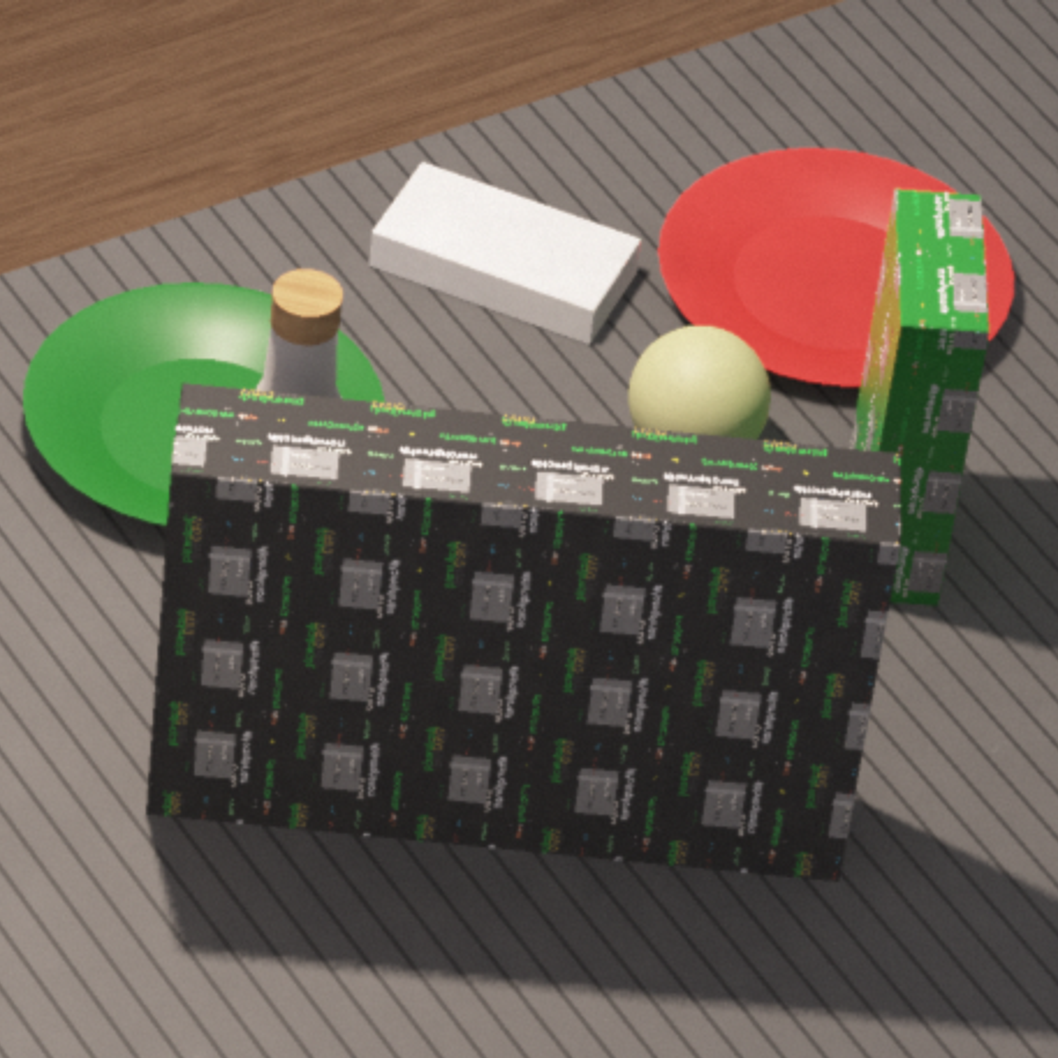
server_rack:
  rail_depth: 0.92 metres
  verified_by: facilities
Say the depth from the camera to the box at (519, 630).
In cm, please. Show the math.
True size ≈ 30.7 cm
Edges: (162, 598), (877, 668)
Size in pixels = √((877 − 162)² + (668 − 598)²) = 718 px
Focal length ≈ 6480 px
Depth = focal length × true size / size in pixels = 6480 × 30.7 / 718 = 277.1 cm
